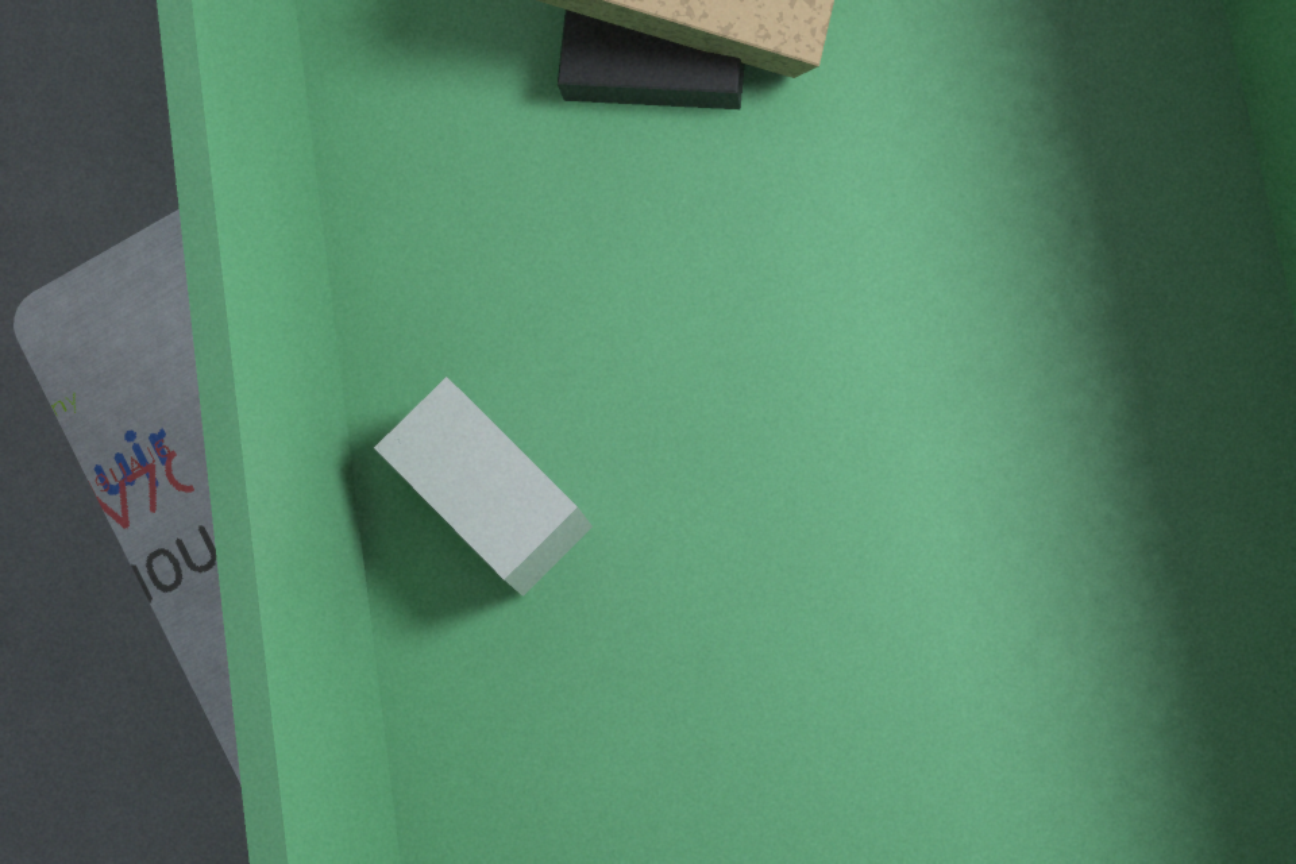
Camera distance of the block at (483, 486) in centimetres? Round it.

86 cm

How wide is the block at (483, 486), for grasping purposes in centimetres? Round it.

4 cm

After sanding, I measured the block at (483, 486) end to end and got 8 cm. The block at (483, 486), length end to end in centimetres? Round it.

8 cm

